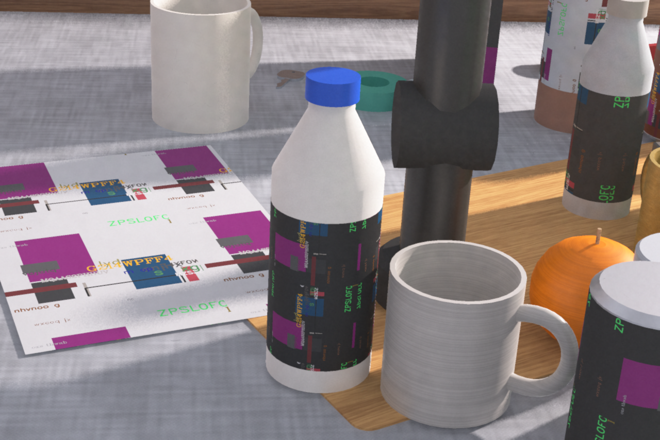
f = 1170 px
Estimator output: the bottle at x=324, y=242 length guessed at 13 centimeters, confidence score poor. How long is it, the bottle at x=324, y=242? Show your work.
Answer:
Depth: about 66.4 cm
Endpoints: (318, 393), (333, 67)
Span in pixels = sqrt((333 - 318)^2 + (393 - 67)^2) = 326 px
Physical span = depth * span in pixels / focal length = 66.4 * 326 / 1170 = 18.5 cm
